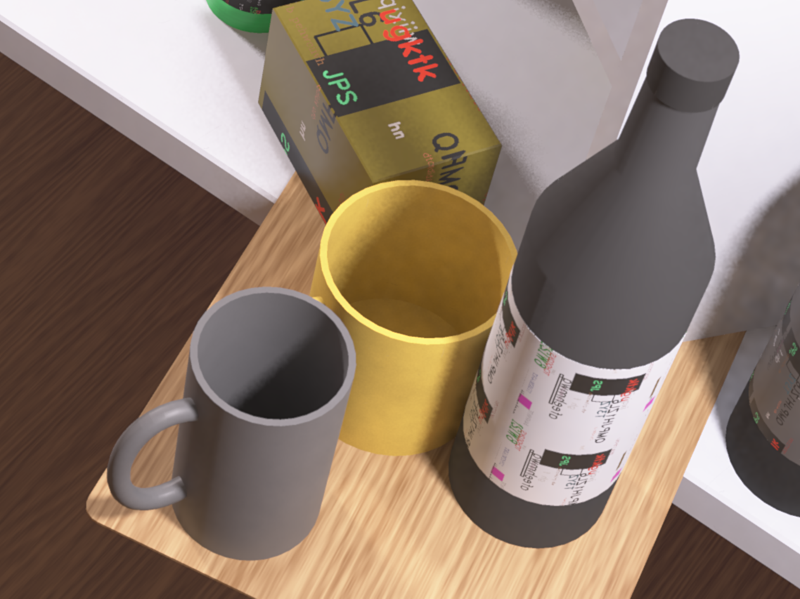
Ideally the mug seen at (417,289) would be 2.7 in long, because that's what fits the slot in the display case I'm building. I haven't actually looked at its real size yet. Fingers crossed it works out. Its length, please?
5 in
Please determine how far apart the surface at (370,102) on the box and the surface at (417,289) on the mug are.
3.7 in
